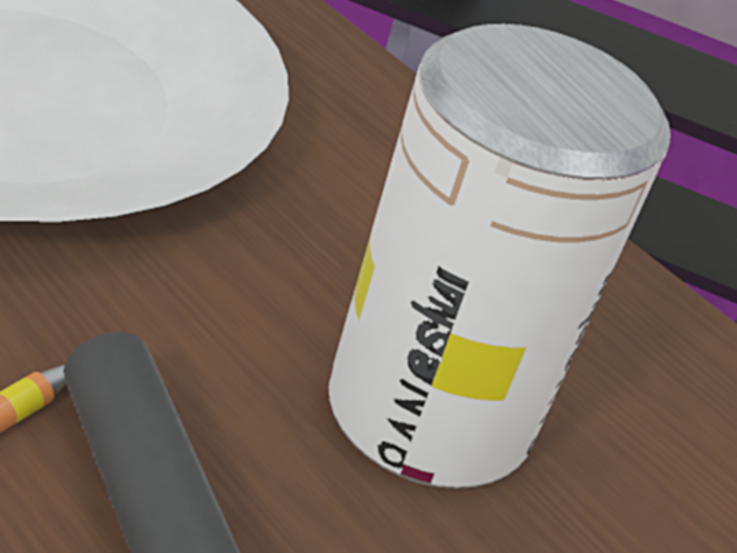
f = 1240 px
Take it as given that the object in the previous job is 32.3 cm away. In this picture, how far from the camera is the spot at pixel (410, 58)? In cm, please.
166.1

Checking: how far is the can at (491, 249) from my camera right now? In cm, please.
30.6

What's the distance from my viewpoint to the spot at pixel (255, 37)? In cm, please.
49.7

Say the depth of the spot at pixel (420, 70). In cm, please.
31.1

